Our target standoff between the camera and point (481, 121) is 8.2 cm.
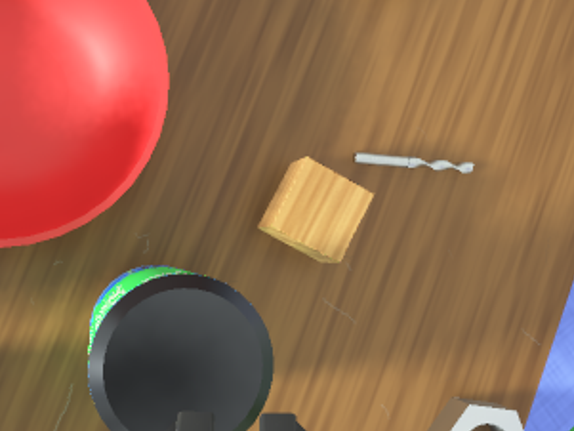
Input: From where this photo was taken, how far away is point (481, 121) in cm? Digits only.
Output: 41.8
